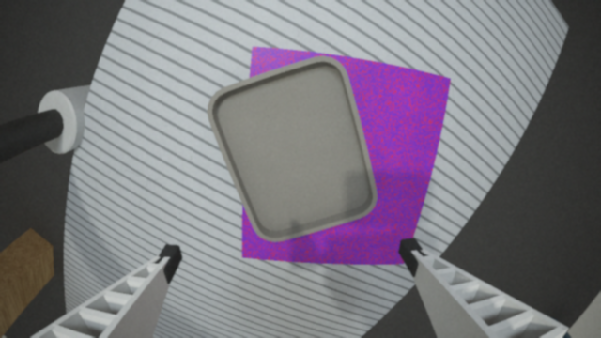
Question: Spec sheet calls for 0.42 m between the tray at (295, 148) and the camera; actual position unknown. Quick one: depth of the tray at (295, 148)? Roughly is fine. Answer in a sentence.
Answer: The distance from the camera to the tray at (295, 148) is 0.32 m.

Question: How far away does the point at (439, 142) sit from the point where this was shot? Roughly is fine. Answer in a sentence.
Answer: The distance from the camera to the point at (439, 142) is 0.33 m.

